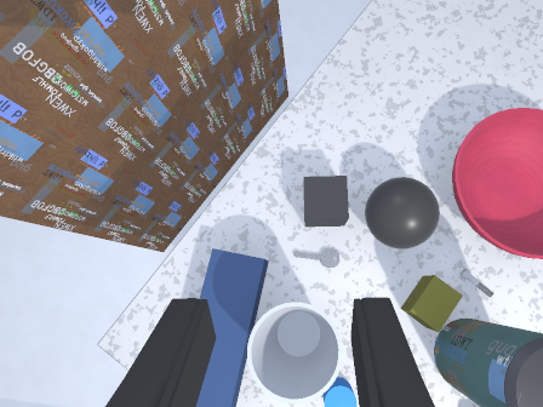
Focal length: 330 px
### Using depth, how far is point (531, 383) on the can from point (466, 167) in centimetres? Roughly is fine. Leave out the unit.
21

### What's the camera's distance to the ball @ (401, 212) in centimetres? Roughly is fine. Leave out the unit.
26

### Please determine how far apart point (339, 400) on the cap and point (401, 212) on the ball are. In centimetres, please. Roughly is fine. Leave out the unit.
17

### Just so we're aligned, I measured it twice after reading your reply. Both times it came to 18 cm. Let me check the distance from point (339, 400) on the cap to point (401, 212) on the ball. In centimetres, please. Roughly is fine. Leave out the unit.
18

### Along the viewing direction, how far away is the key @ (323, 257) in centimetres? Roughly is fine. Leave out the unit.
34

